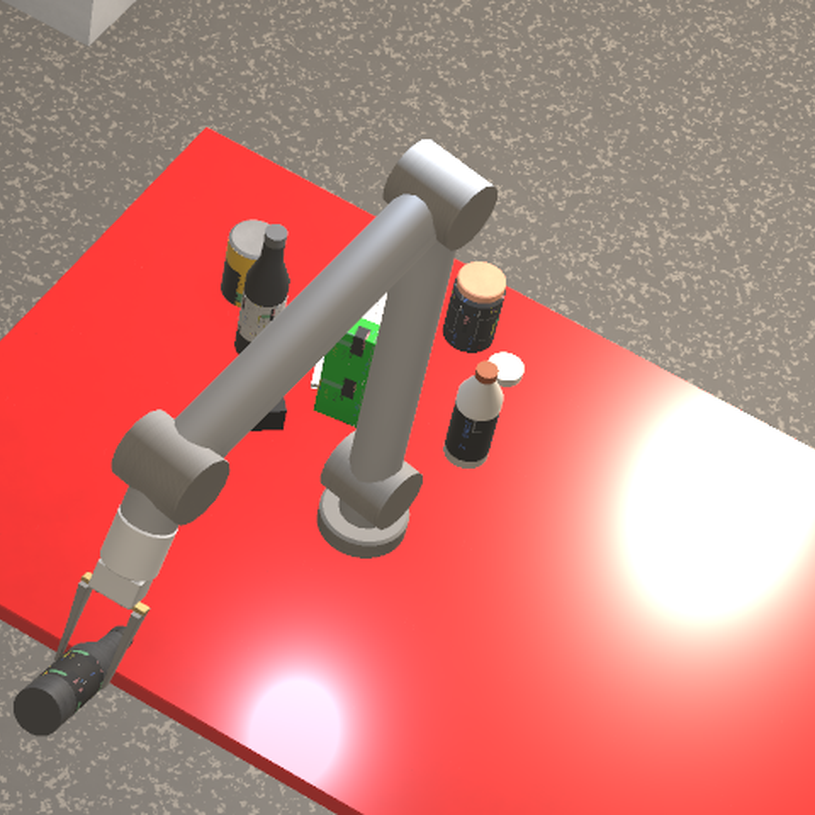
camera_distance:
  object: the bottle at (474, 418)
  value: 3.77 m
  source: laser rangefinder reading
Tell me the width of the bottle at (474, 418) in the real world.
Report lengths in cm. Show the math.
Depth = 377.0 cm (your figure)
Opposite edges: (454, 409), (495, 420)
Span in pixels = √((495 - 454)² + (420 - 409)²) = 42 px
Focal length ≈ 3030 px
True span = depth · span in pixels / focal length = 377.0 · 42 / 3030 = 5.2 cm
